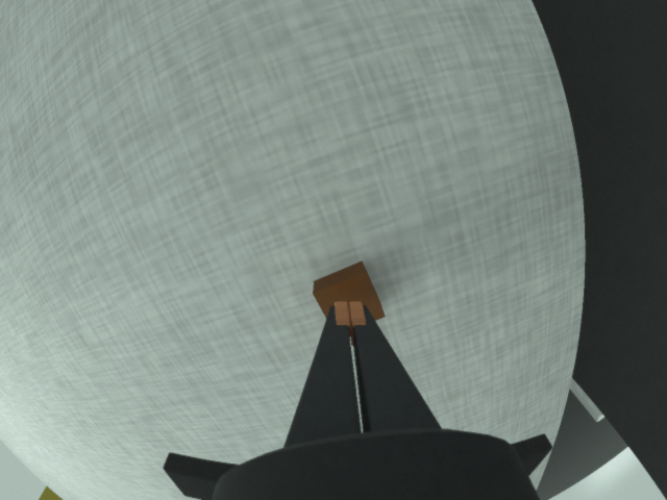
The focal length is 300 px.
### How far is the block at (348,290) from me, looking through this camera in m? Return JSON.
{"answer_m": 0.148}

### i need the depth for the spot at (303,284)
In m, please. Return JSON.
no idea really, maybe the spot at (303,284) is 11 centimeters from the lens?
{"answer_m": 0.164}

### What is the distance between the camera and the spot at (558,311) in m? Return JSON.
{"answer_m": 0.176}

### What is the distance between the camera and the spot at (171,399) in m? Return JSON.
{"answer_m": 0.195}

